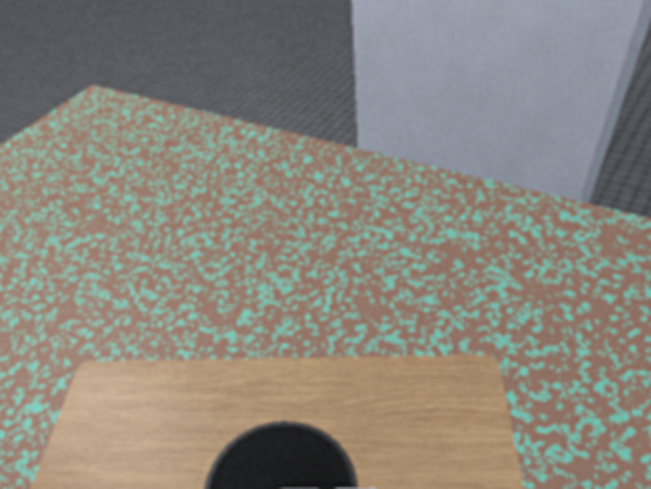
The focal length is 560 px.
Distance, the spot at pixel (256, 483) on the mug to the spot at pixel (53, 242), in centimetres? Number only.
44.2
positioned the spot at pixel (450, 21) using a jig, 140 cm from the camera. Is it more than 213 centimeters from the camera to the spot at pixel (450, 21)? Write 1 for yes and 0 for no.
0
